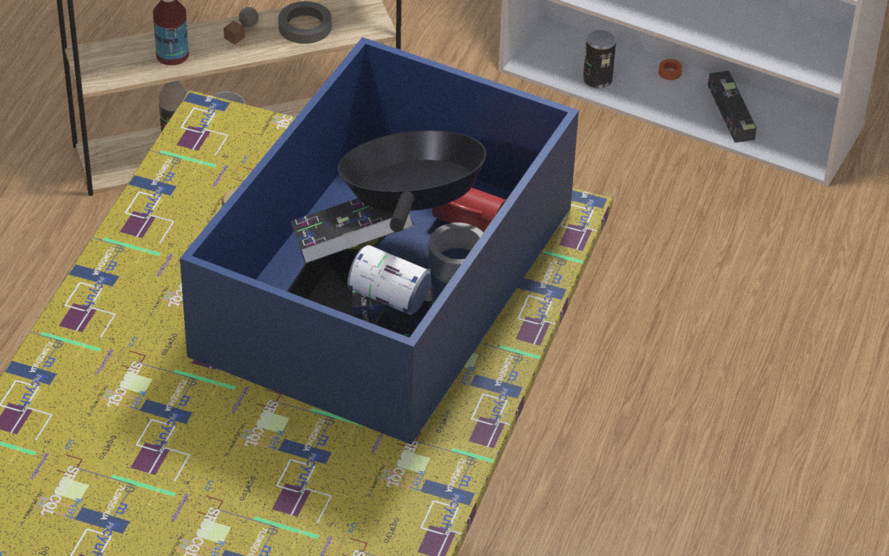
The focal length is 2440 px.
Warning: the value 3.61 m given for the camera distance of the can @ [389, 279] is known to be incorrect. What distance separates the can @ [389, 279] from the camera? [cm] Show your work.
Actual span: about 12.2 cm
Edge pixels: (352, 264), (426, 295)
Span in pixels = sqrt((426 - 352)^2 + (295 - 264)^2) = 80 px
Distance from the camera = focal length * actual span / span in pixels = 2440 * 12.2 / 80 = 372.1 cm
